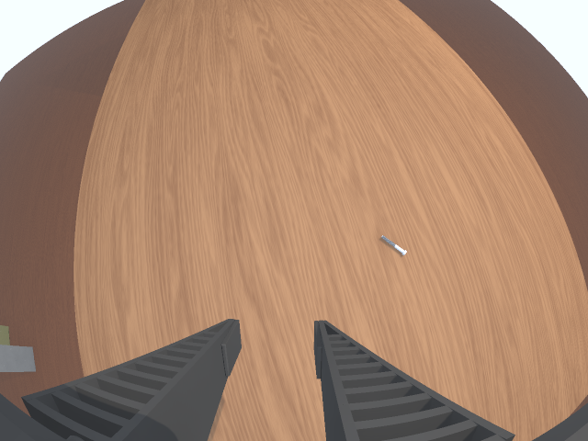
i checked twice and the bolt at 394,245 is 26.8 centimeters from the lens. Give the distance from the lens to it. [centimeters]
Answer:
26.8 cm
